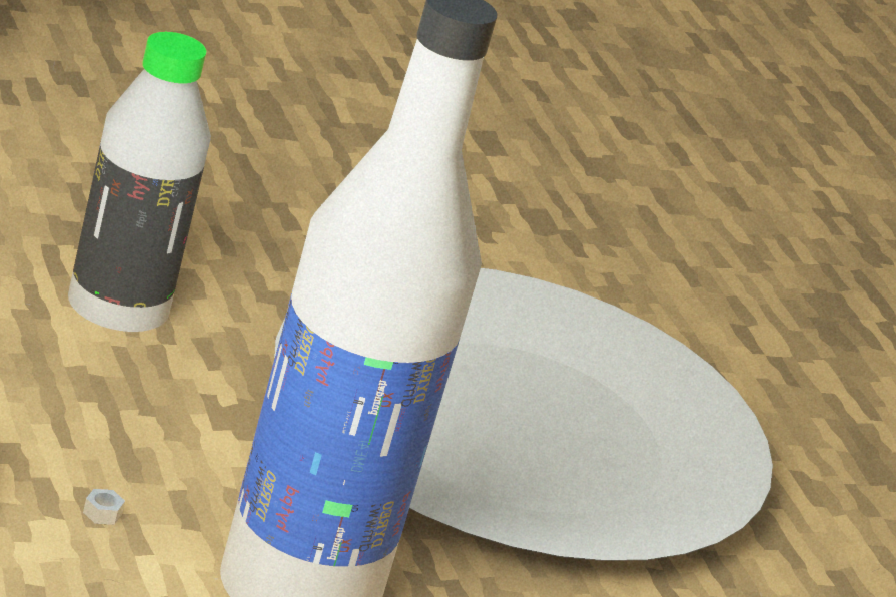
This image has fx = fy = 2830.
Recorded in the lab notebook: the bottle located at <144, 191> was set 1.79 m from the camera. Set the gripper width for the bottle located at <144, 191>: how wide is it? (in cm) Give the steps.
Distance from the camera = 179.0 cm (given)
Edge pixels: (95, 170), (198, 192)
Span in pixels = √((198 − 95)² + (192 − 170)²) = 105 px
True span = distance from the camera × span in pixels / focal length = 179.0 × 105 / 2830 = 6.6 cm
